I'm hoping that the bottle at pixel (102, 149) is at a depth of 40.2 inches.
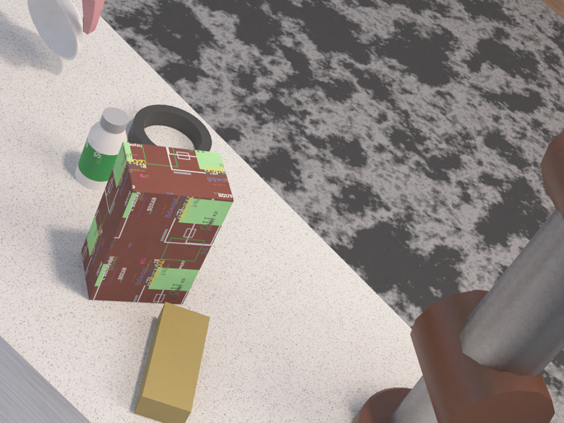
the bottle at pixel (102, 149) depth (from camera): 48.4 inches
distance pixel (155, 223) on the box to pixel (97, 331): 5.3 inches
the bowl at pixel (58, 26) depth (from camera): 54.8 inches
